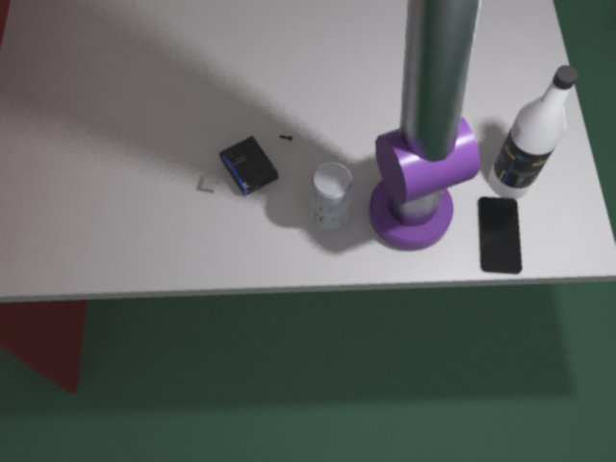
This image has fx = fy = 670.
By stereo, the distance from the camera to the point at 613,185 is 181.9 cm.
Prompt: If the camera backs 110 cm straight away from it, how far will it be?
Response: 291.9 cm

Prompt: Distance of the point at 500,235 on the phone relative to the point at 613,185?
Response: 93.3 cm

